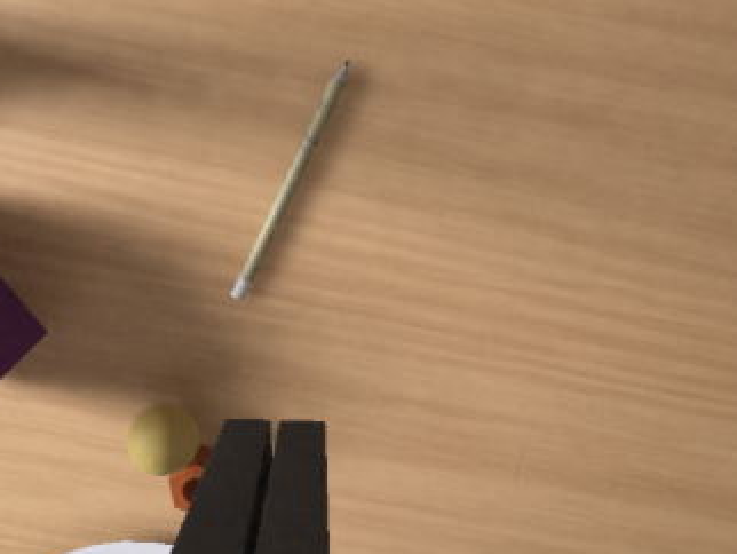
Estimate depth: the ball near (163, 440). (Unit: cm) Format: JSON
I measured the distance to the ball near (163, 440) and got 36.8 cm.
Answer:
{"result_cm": 36.8}
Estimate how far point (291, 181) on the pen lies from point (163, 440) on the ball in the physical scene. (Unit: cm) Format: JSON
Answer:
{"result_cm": 17.1}
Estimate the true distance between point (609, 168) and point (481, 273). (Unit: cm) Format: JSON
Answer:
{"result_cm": 8.8}
